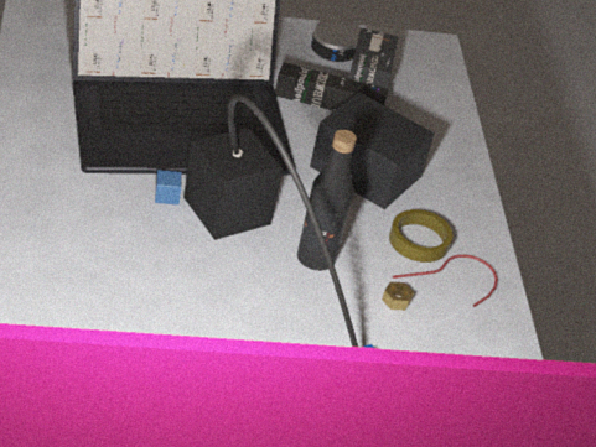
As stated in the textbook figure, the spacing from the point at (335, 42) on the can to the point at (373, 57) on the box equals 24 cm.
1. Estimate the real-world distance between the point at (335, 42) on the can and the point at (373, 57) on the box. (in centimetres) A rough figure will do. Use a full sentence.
Going straight from the point at (335, 42) on the can to the point at (373, 57) on the box covers 24 cm.
